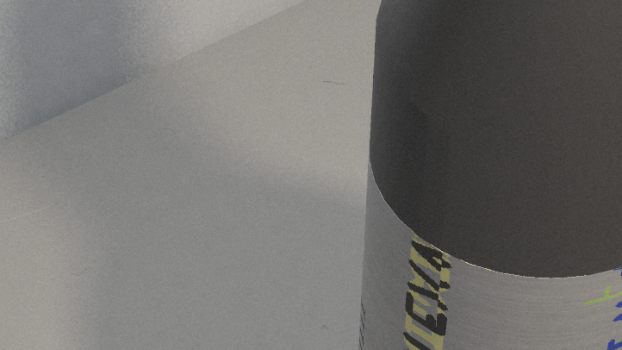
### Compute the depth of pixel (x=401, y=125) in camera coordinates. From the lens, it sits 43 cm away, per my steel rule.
43 cm.

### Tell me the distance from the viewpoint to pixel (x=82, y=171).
67.2 cm.

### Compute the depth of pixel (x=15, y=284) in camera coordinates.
63.6 cm.

